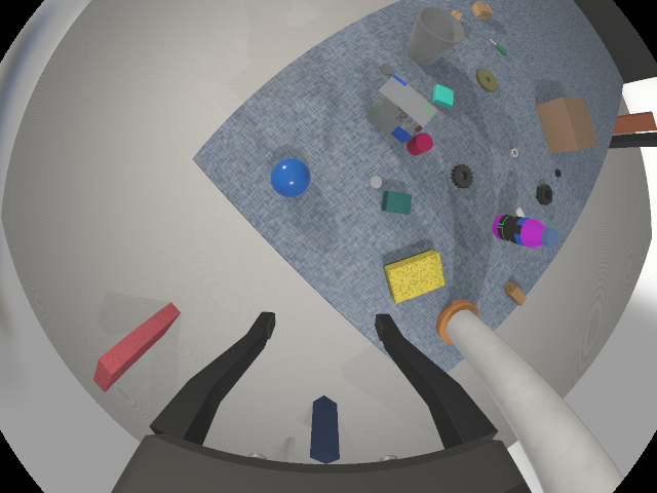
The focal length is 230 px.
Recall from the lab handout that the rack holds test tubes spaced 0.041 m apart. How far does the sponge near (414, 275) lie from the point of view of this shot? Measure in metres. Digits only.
0.338
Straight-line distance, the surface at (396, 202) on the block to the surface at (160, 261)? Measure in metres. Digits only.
1.495
